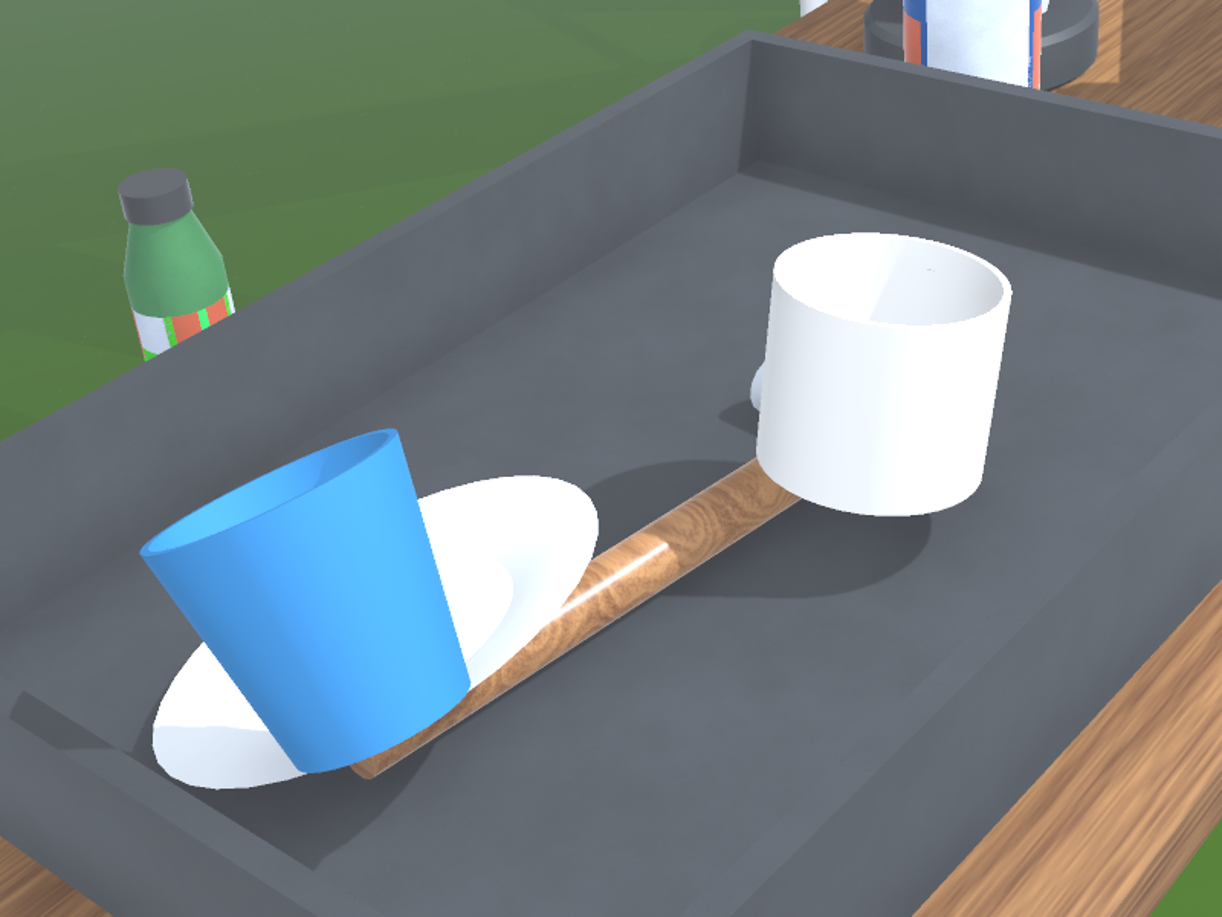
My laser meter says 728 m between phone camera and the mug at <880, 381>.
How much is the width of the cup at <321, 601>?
~75 mm.
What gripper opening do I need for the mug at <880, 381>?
~88 mm.
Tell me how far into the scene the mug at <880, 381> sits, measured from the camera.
Roughly 728 mm. The 728 m figure must have the wrong number or unit.
